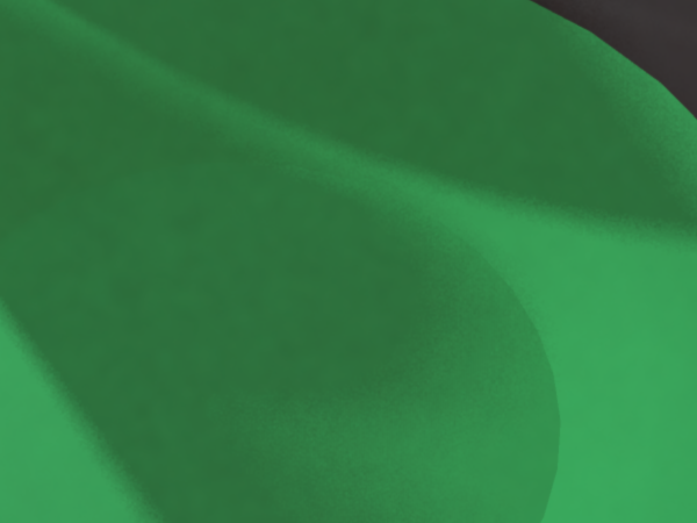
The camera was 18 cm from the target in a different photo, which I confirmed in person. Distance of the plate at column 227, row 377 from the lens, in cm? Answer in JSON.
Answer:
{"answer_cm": 58.7}
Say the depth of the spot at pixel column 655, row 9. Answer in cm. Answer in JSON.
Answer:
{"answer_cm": 65.7}
